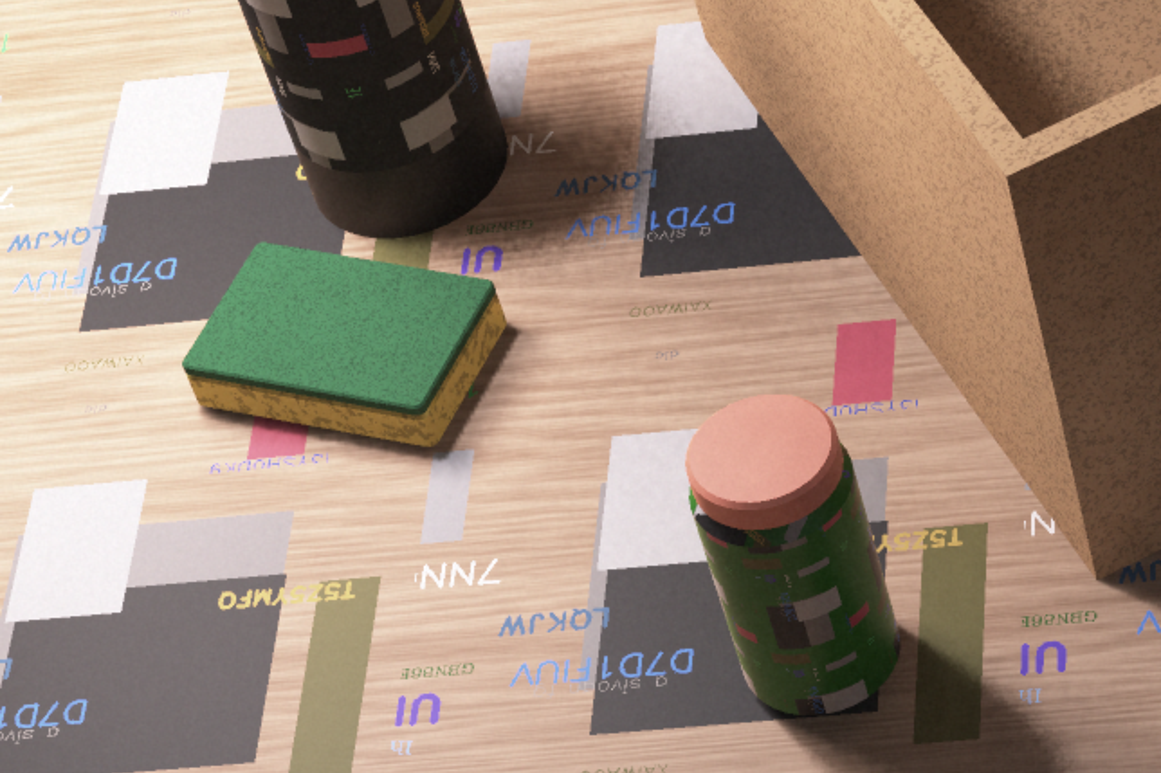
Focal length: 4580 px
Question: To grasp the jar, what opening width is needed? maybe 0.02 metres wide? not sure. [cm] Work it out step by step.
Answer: Depth ≈ 169.9 cm
Opposite edges: (715, 579), (869, 530)
Span in pixels = √((869 − 715)² + (579 − 530)²) = 162 px
Actual span = depth × span in pixels ÷ focal length = 169.9 × 162 ÷ 4580 = 6.0 cm
